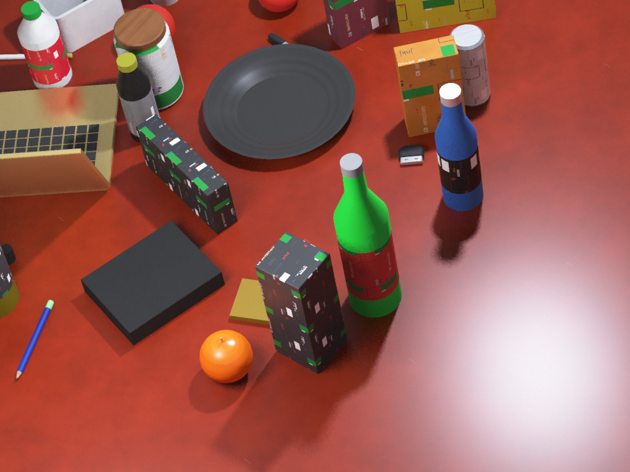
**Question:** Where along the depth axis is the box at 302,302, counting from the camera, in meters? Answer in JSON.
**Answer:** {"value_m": 3.02}

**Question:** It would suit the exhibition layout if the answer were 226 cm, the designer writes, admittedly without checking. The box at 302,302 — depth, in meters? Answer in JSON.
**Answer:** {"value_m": 3.02}

